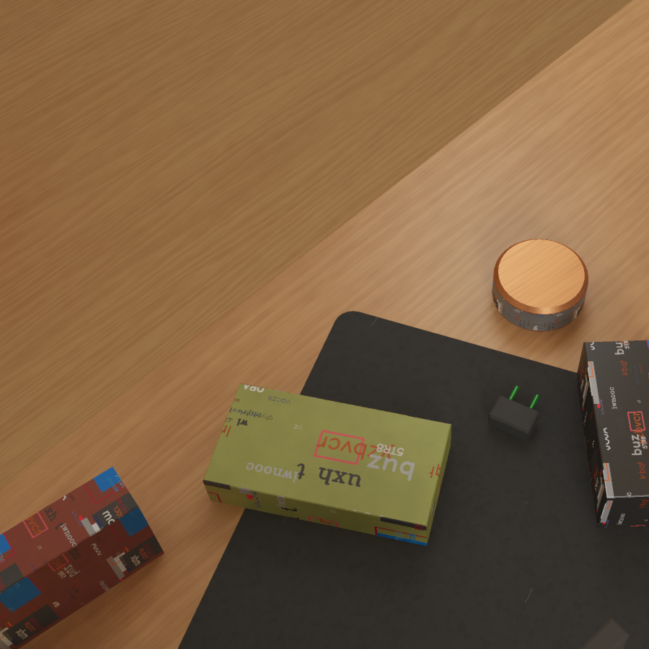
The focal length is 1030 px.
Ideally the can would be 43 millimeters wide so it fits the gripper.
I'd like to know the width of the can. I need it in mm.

83 millimeters

